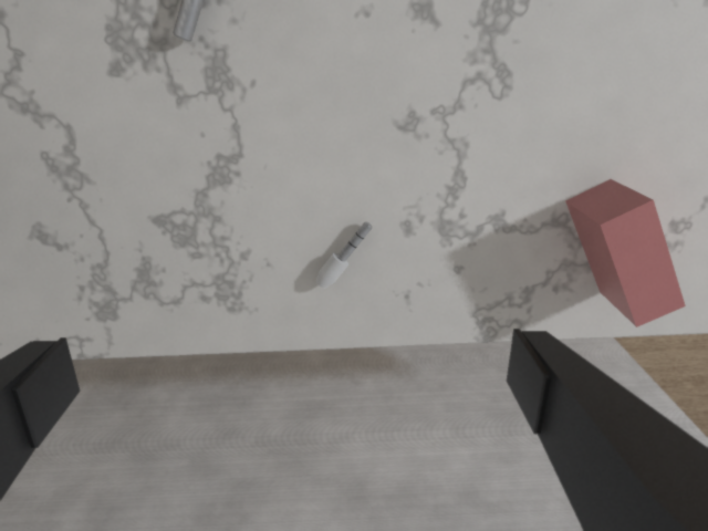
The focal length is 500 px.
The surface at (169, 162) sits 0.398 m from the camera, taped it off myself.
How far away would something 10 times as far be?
3.98 m
